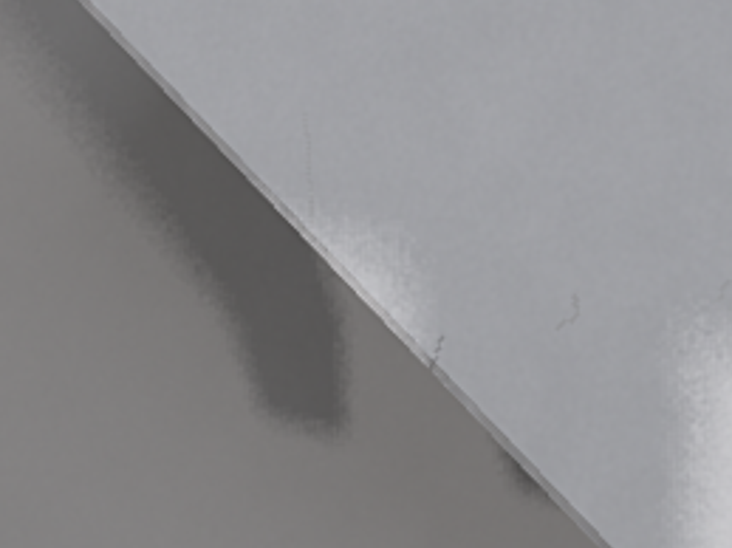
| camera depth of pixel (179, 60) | 127 millimeters |
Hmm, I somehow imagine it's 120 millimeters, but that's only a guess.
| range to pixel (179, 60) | 127 millimeters |
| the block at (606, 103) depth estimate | 111 millimeters |
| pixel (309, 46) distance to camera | 122 millimeters |
